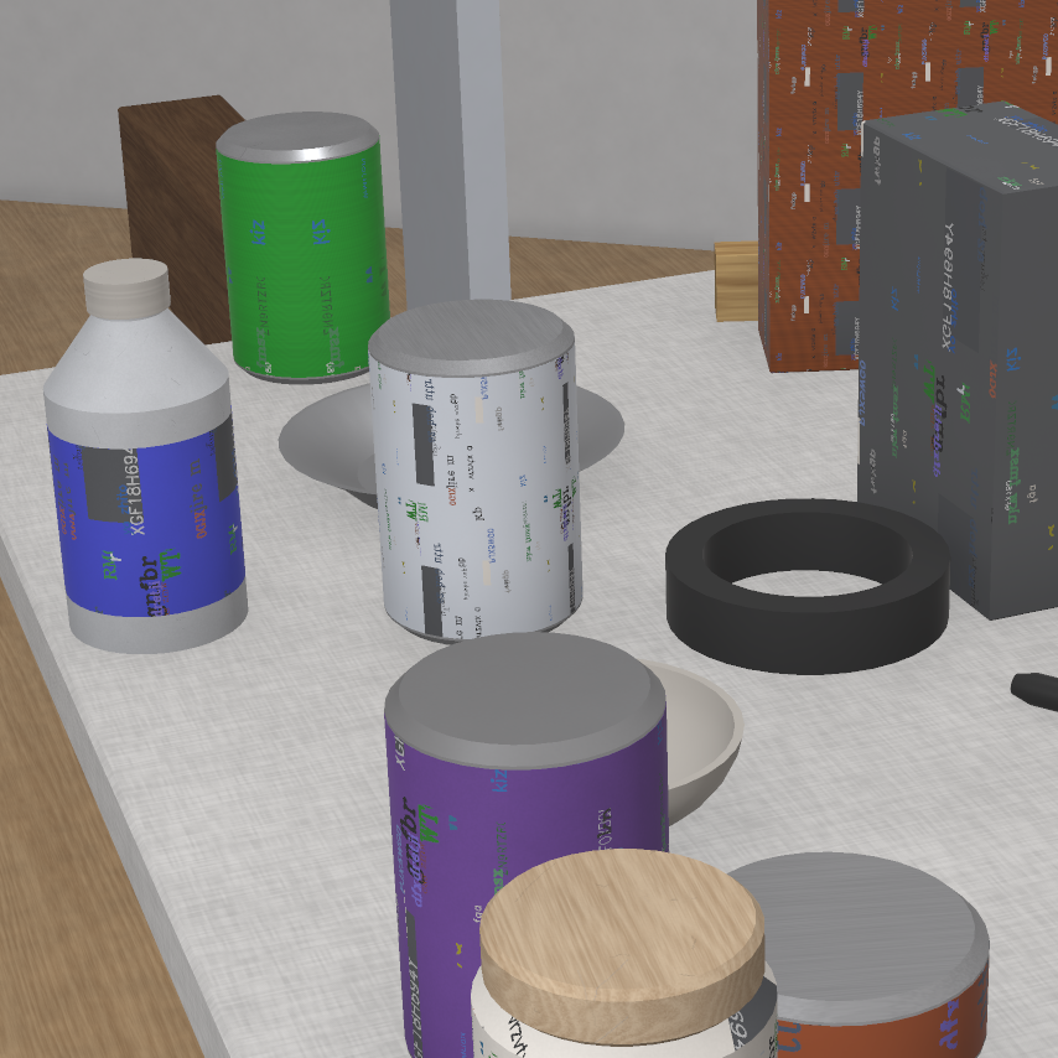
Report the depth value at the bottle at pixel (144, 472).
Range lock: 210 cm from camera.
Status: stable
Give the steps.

Distance = 210.0 cm (given)
So the depth is 210.0 cm.
